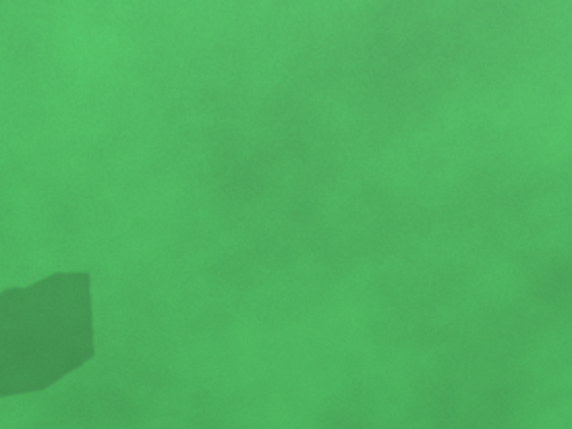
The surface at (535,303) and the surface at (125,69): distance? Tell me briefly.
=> 14.3cm or so.
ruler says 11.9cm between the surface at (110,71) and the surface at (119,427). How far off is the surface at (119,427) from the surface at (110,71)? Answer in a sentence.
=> The stated value is 11.9cm.
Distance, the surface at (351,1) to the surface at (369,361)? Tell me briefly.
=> 11.4cm
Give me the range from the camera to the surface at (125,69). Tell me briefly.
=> Depth: 21.6cm.
